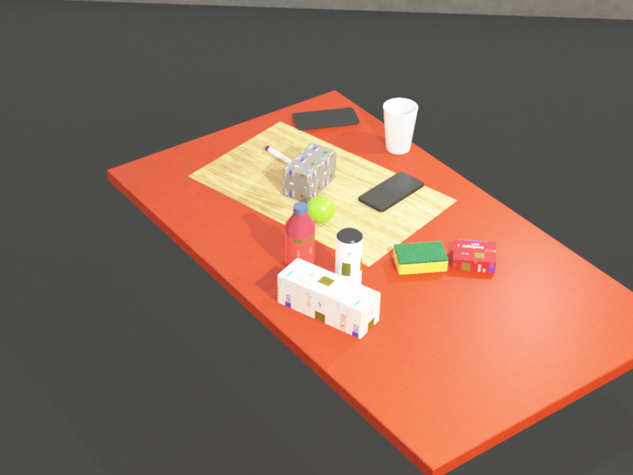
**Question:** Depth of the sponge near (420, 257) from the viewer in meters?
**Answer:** 2.65

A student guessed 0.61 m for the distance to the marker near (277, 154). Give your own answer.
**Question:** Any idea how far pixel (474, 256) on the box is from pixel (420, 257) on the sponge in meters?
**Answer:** 0.11

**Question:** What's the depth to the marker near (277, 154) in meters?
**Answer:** 3.01

